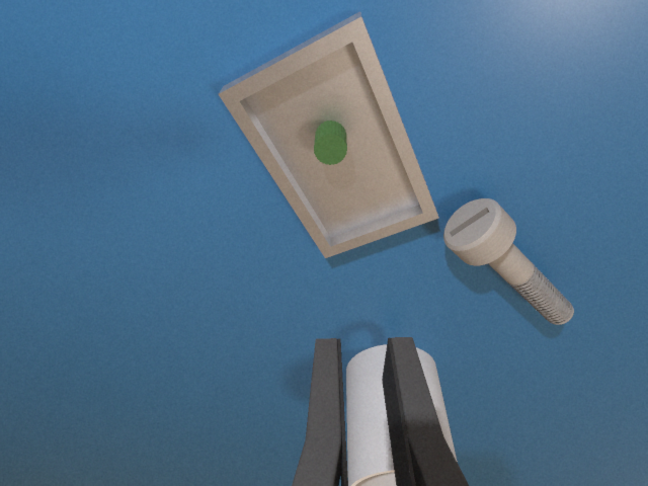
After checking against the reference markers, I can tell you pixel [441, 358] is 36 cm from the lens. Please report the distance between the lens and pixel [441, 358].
36 cm

